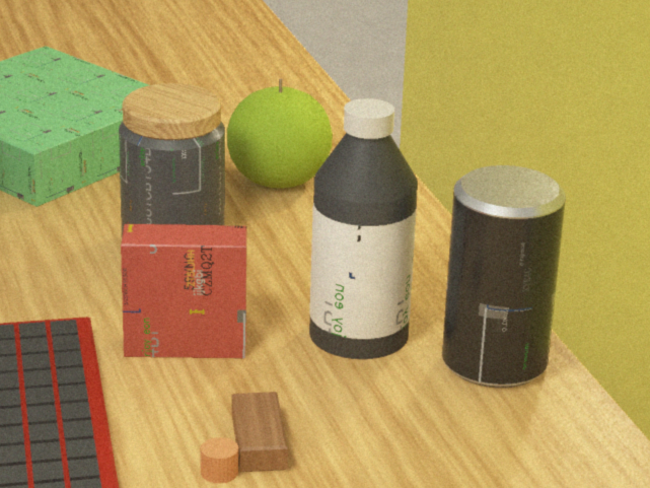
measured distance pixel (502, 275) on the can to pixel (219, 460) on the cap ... 7.9 in
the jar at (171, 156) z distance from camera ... 44.3 in
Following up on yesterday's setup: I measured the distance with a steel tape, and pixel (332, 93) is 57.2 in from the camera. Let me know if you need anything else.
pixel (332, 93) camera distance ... 57.2 in
